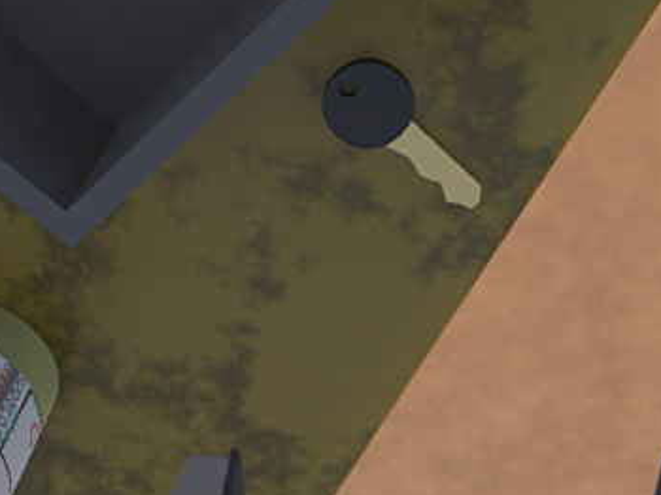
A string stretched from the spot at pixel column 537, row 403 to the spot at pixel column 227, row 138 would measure 946 millimeters.
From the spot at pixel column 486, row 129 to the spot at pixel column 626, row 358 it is 911 millimeters.
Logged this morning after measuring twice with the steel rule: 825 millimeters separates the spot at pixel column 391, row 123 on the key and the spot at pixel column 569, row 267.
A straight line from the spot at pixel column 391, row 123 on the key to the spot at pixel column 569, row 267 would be 825 millimeters long.
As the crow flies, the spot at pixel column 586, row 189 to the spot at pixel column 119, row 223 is 784 millimeters.
